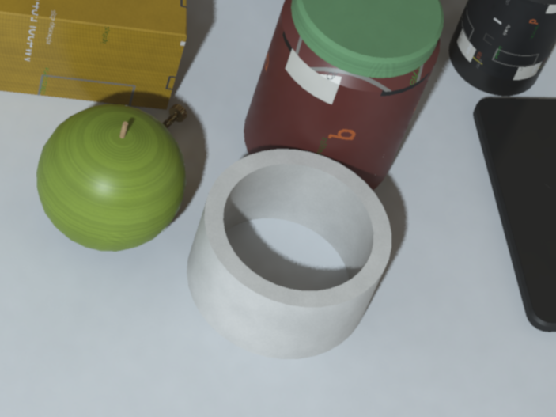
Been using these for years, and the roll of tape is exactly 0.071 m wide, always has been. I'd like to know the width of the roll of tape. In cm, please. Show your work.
Real size ≈ 7.1 cm (from the question)
No estimate is needed, so the answer is 7.1 cm.
